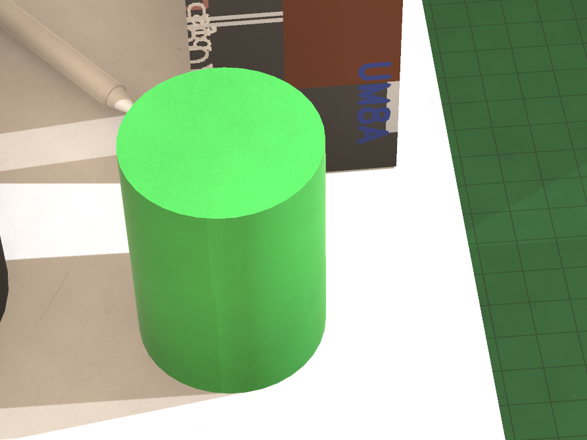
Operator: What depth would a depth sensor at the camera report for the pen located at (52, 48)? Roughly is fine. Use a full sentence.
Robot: The pen located at (52, 48) sits 23in from the camera.
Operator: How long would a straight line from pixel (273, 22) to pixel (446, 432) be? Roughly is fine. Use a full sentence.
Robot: The 3D distance between pixel (273, 22) and pixel (446, 432) comes to 5in.
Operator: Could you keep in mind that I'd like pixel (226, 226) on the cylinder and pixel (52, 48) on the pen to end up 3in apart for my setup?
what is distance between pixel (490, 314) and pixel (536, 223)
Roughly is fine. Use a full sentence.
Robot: In the real scene, pixel (490, 314) and pixel (536, 223) are separated by 4in, point to point.
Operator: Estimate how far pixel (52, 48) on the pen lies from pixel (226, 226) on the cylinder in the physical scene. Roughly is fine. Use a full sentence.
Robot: The segment joining pixel (226, 226) on the cylinder and pixel (52, 48) on the pen has a length of 6in.
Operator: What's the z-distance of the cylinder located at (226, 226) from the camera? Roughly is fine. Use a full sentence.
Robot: Seen from the camera, the cylinder located at (226, 226) lies at a depth of 18in.
